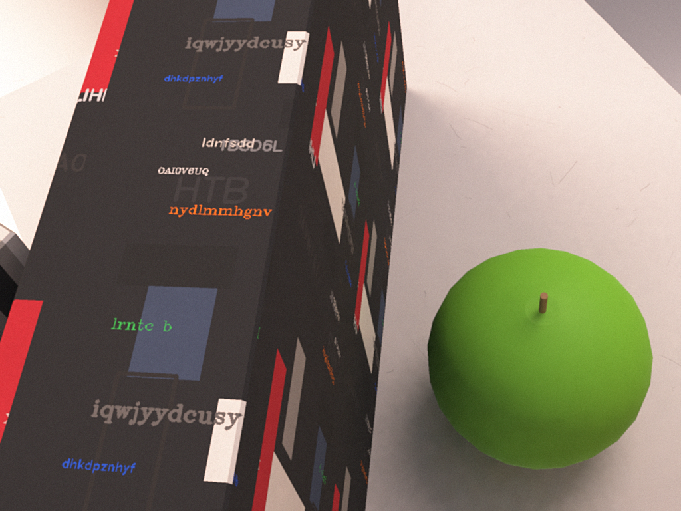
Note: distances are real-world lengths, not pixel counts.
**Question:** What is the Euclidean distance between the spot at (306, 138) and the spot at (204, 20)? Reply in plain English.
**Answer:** It's about 4 centimeters.

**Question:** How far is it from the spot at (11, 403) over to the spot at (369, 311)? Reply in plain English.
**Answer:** The distance is about 18.5 centimeters.

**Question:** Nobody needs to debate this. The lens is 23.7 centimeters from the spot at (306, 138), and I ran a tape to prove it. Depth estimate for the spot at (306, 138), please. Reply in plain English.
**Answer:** That's given as 23.7 centimeters.

